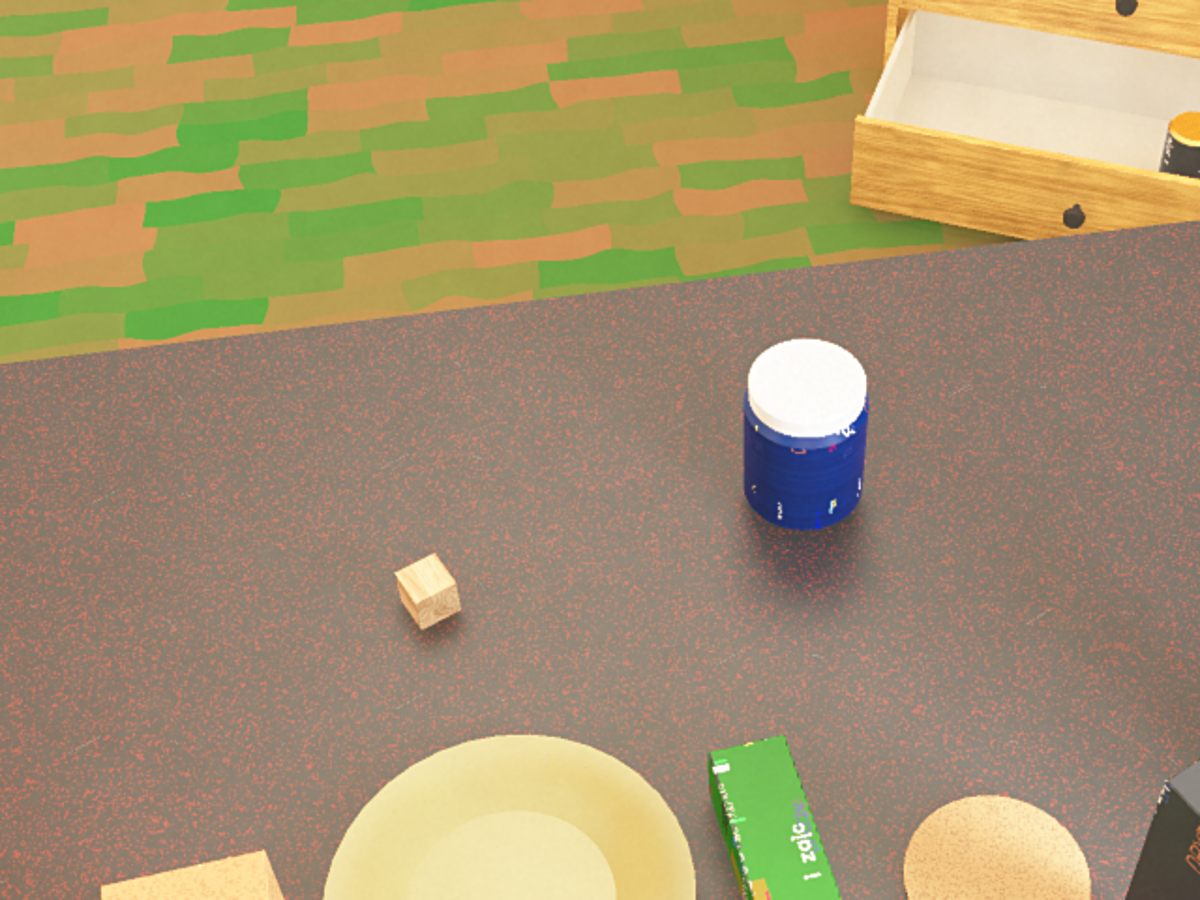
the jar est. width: 0.072 m
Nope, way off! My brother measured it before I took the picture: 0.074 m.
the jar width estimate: 0.074 m
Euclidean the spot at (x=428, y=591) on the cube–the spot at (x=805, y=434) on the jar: 0.247 m
